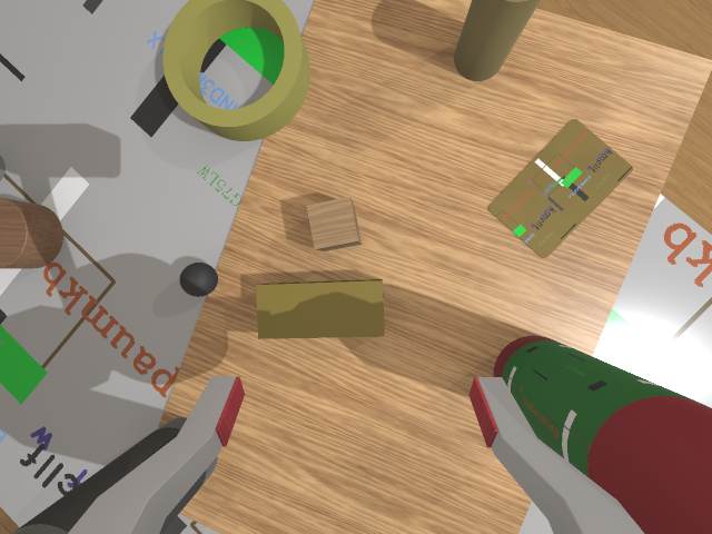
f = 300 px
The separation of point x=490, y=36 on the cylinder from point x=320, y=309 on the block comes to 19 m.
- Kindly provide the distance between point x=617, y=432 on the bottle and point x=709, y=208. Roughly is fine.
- ~147cm.
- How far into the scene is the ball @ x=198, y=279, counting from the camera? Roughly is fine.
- ~21cm.
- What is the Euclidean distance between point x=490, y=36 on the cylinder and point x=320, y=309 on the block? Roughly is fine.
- About 19cm, going by the photo. Is 19 m a typo?
